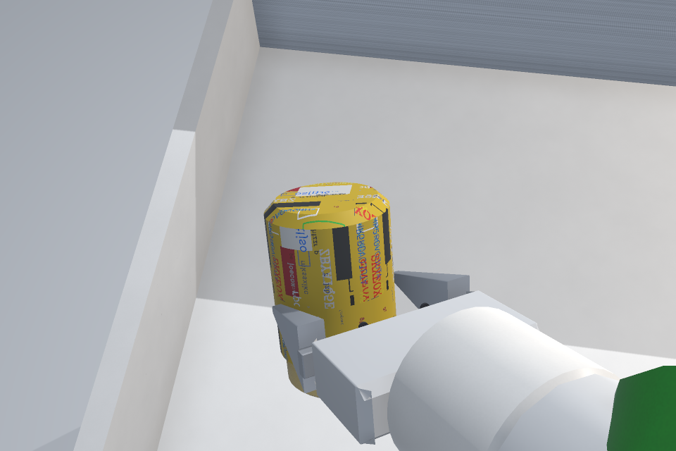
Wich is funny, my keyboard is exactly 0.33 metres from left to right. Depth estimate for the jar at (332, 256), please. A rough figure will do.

The jar at (332, 256) sits about 0.35 metres away.

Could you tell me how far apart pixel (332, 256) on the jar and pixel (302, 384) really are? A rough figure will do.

Looks like 0.06 metres.

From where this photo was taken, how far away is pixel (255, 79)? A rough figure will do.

Looks like 0.78 metres.

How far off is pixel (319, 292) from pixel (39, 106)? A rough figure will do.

I'd say 1.84 metres.

